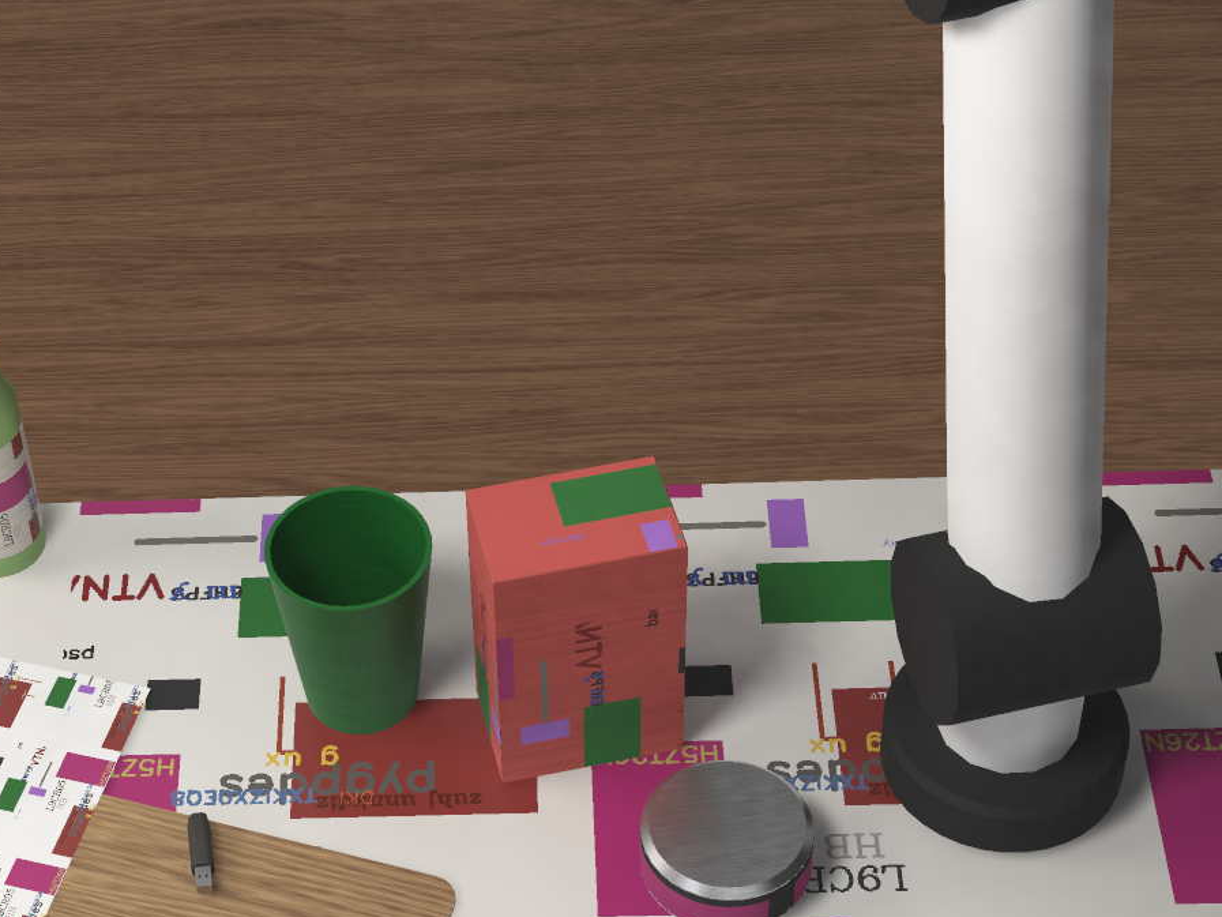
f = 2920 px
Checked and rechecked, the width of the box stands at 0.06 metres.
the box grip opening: 0.06 metres
